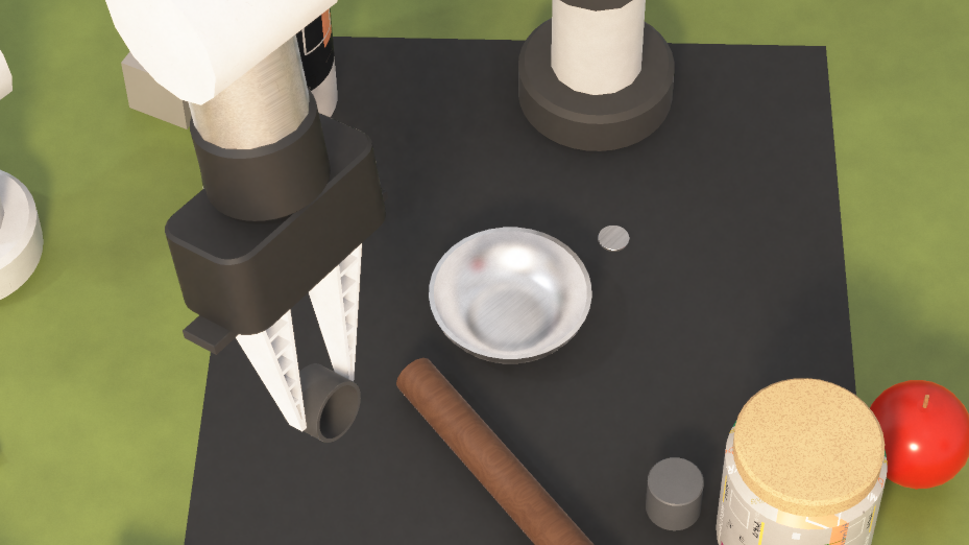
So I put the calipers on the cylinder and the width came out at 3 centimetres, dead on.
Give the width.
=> 3 centimetres
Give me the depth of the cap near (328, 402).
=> Roughly 116 centimetres
